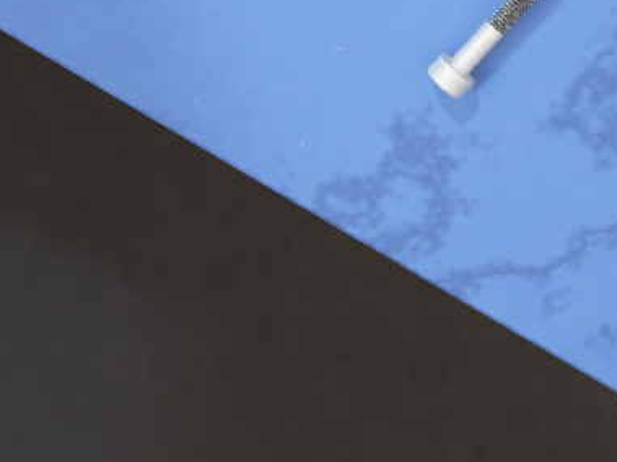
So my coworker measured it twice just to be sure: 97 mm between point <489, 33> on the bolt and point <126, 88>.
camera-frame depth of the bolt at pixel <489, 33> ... 241 mm.
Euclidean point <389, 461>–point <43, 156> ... 323 mm.
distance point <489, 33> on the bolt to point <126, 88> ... 97 mm.
